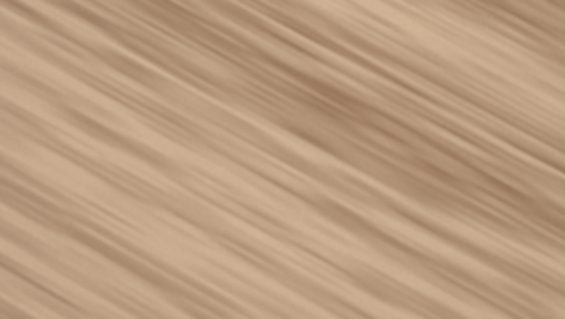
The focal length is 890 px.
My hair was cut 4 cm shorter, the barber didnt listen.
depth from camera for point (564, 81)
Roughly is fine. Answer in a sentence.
I'd estimate 15 cm.

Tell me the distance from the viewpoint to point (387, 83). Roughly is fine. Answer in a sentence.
The camera is 15 cm from point (387, 83).

